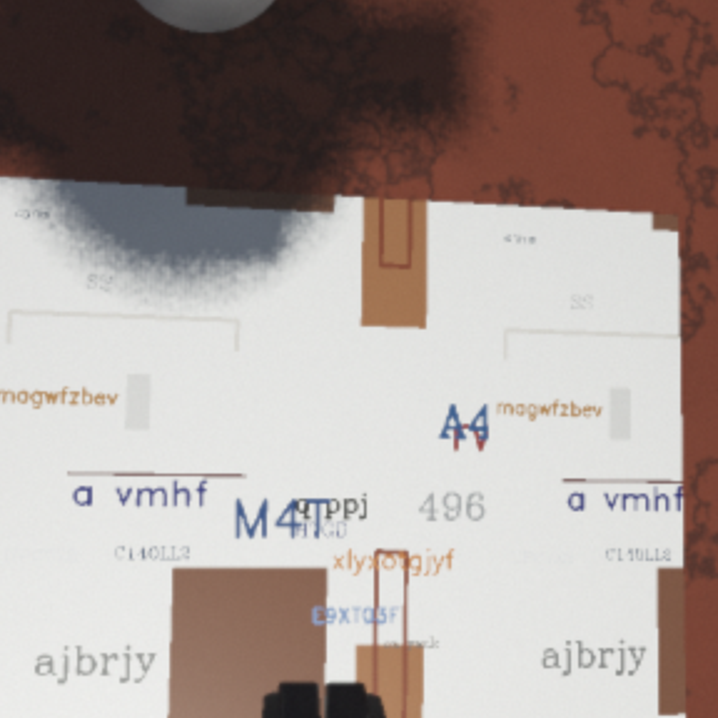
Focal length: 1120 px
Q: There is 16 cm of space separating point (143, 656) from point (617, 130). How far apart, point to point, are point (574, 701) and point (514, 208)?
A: ~11.1 cm
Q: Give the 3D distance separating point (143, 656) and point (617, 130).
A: 16 cm
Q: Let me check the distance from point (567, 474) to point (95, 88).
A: ~13.6 cm
